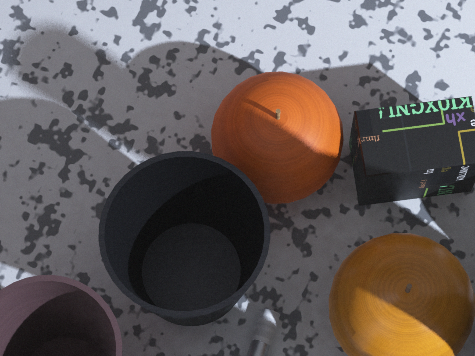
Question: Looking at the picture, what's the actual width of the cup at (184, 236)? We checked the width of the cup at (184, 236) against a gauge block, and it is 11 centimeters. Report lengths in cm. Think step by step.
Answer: Physical span ~ 11.0 cm, as given
There's nothing to calculate: the width is 11.0 cm.
